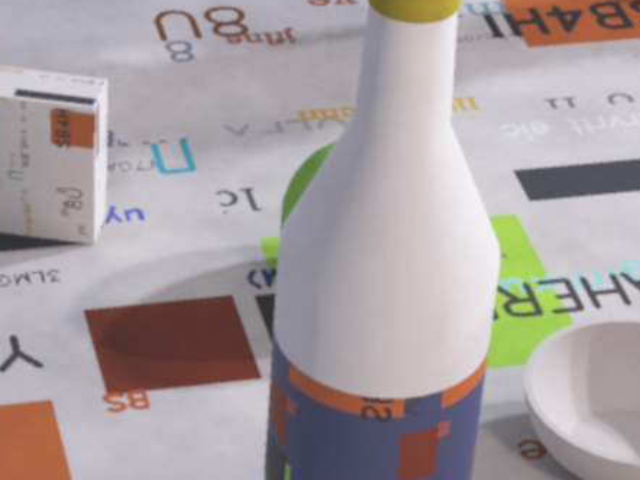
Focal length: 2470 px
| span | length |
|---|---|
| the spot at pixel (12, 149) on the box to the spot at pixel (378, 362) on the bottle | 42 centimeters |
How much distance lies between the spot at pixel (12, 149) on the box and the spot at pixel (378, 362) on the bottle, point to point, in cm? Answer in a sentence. I get 42 centimeters.
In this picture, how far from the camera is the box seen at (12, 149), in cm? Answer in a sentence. The camera is 136.1 centimeters from the box seen at (12, 149).
